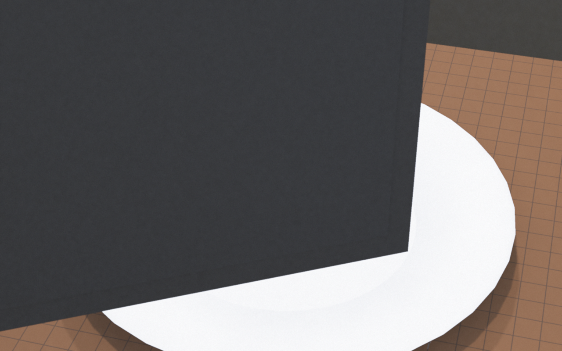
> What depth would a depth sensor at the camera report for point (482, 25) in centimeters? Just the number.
105.3
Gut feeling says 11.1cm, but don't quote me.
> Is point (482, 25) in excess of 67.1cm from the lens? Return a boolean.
True
